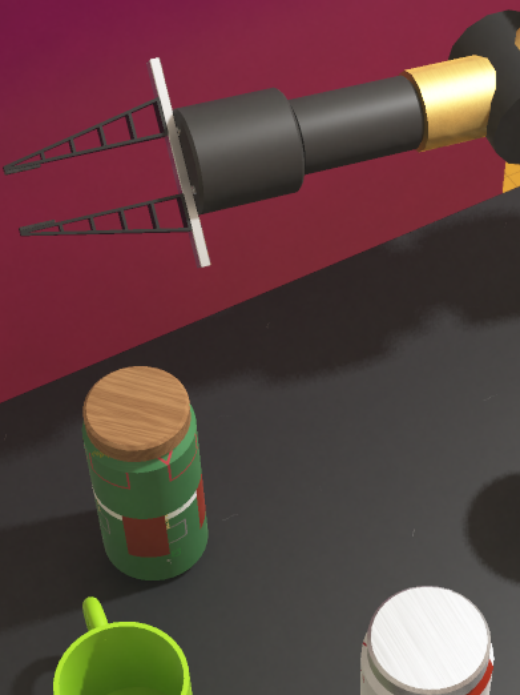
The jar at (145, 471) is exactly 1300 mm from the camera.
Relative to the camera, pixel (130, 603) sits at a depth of 1416 mm.
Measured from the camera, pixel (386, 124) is 1319 mm away.
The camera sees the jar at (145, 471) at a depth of 1300 mm.
